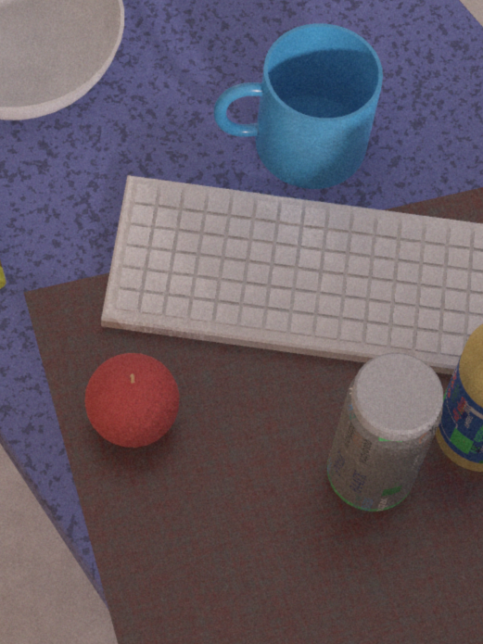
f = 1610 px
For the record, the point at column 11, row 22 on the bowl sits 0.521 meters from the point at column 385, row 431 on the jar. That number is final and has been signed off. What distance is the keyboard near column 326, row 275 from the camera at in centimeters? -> 123.8 centimetres
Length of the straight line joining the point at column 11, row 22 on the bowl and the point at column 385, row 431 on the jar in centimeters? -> 52.1 centimetres
